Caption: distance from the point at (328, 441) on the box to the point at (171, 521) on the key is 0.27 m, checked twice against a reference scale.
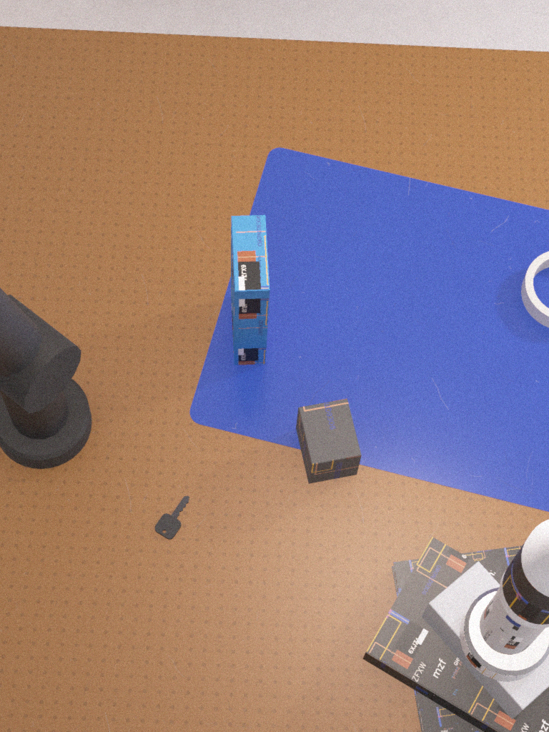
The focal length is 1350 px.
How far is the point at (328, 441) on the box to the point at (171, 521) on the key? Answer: 0.27 m
